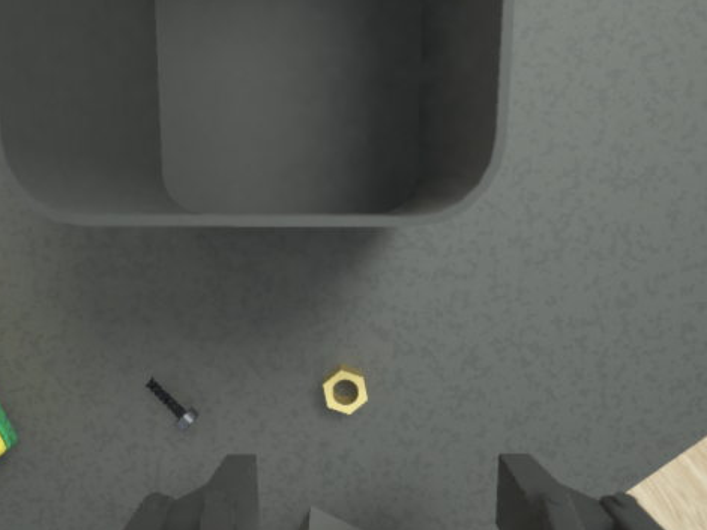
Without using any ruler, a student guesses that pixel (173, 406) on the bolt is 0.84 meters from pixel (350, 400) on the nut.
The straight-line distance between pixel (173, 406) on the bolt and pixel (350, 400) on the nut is 0.072 meters.
